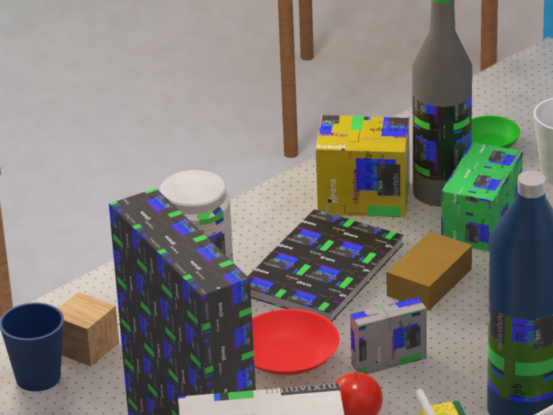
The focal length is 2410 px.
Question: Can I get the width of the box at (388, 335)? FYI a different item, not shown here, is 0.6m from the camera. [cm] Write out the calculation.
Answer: Depth ≈ 280.1 cm
Endpoints: (350, 346), (426, 326)
Apparent size = √((426 - 350)² + (346 - 326)²) = 79 px
True size = depth · apparent size / focal length = 280.1 · 79 / 2410 = 9.2 cm
